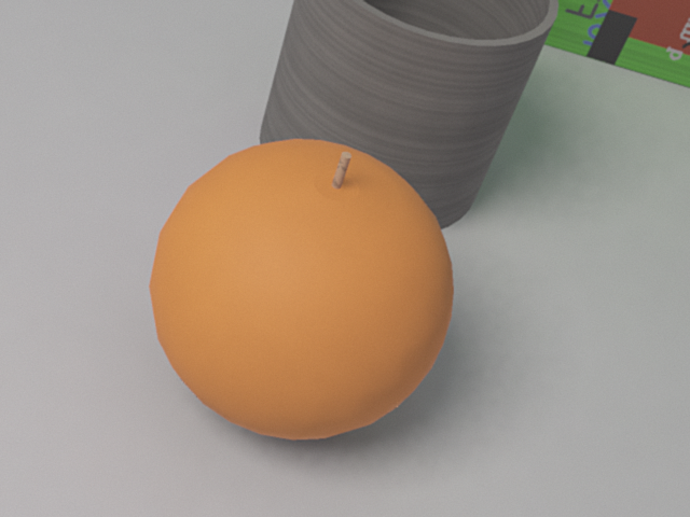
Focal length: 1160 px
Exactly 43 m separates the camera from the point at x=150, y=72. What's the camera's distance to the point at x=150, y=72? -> About 43 cm, going by the photo. Is 43 m a typo?
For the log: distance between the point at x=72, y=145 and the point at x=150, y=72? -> about 5.4 cm
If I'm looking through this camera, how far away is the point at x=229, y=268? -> about 28 cm
